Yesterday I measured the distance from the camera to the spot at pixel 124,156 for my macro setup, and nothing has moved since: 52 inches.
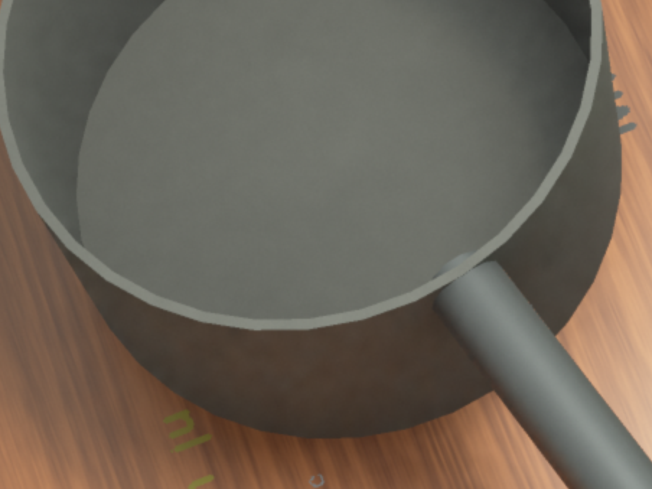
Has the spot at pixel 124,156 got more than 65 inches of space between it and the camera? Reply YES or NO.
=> NO
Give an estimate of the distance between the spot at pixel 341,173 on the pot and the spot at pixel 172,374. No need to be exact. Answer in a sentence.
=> The vector from the spot at pixel 341,173 on the pot to the spot at pixel 172,374 has a length of 3 inches.
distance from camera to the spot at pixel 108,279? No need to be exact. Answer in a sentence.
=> In camera coordinates, the spot at pixel 108,279 has a depth of 47 inches.
